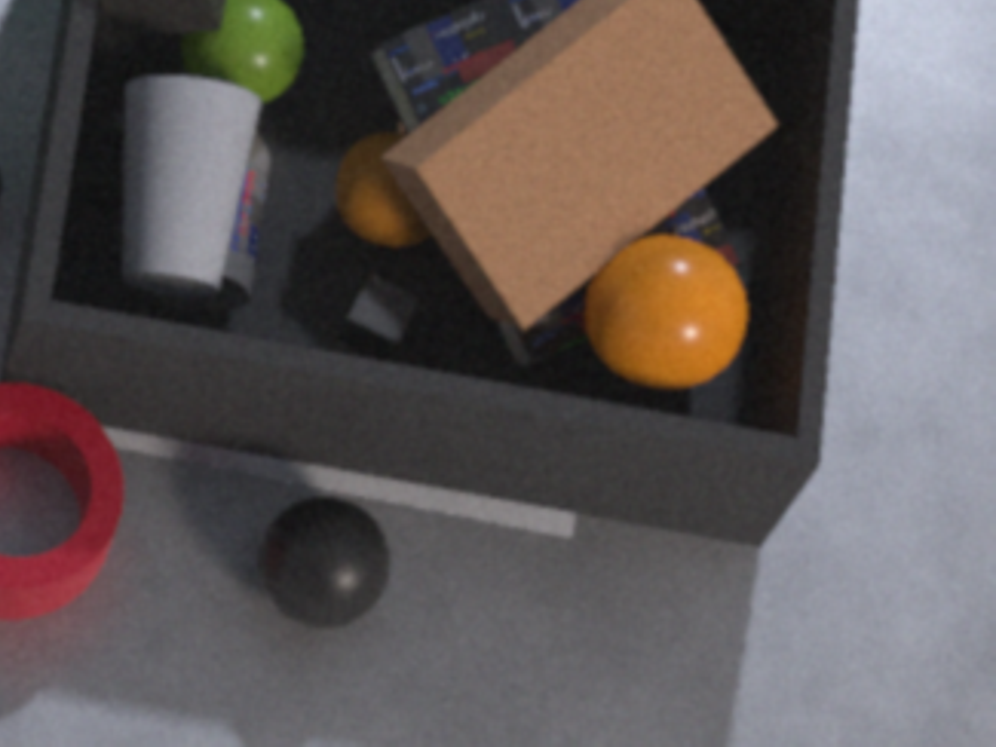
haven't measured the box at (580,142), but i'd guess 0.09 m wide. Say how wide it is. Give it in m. Around 0.11 m
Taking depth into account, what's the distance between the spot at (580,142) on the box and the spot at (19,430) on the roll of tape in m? Around 0.32 m
